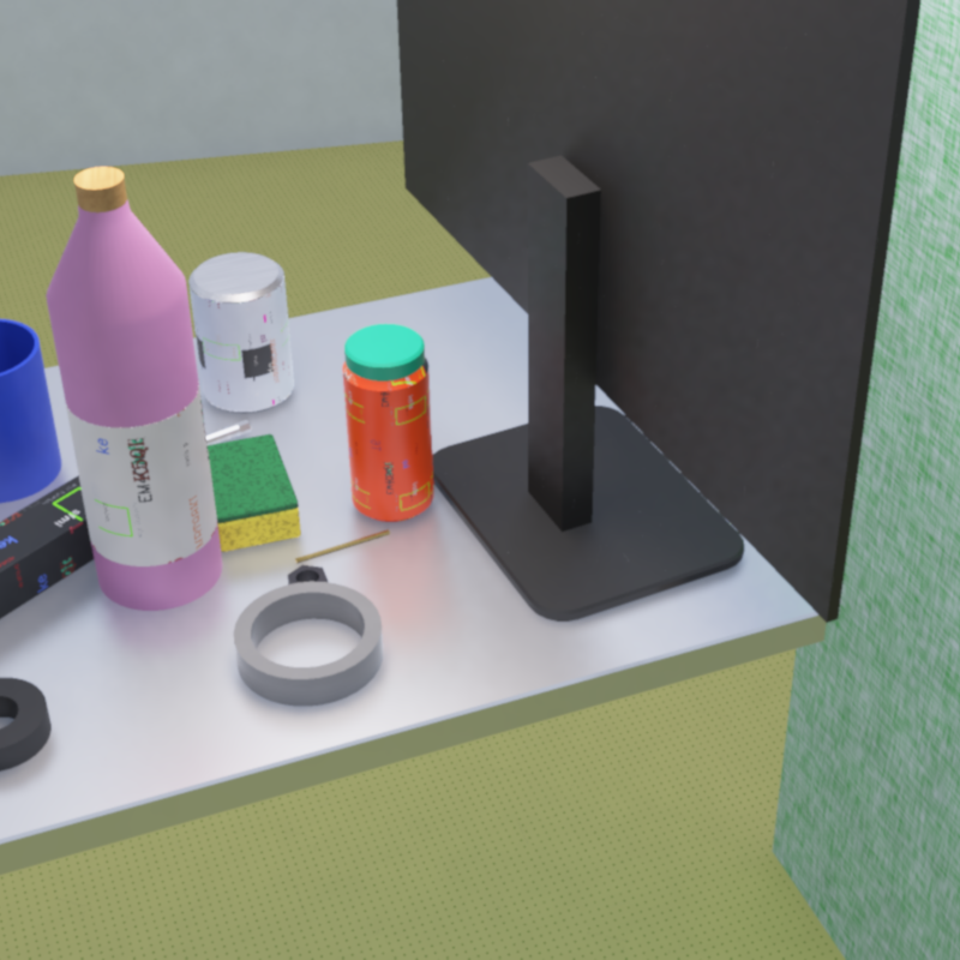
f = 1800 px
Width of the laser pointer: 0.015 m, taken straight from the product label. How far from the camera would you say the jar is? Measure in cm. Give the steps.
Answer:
Actual size ≈ 5.9 cm
Edge pixels: (347, 424), (429, 421)
Size in pixels = √((429 − 347)² + (424 − 421)²) = 82 px
Depth = focal length × actual size / size in pixels = 1800 × 5.9 / 82 = 129.5 cm
